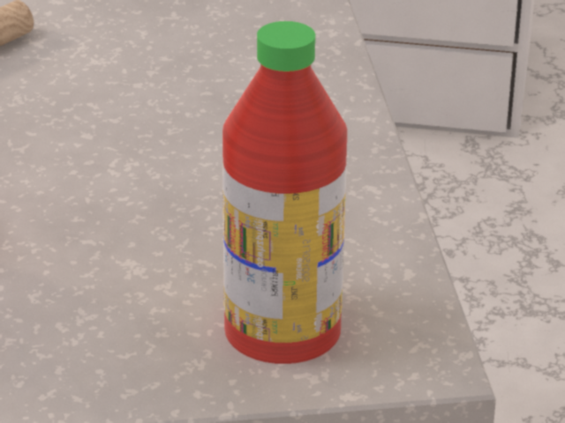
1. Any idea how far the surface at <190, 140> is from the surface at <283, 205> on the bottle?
26.5 centimeters
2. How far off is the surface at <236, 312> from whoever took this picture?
101.8 centimeters
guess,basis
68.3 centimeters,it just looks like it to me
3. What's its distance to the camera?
101.8 centimeters
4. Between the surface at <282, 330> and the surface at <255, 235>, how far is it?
6.2 centimeters
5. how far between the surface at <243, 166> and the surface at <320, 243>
6.3 centimeters
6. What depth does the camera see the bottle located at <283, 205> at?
96.5 centimeters
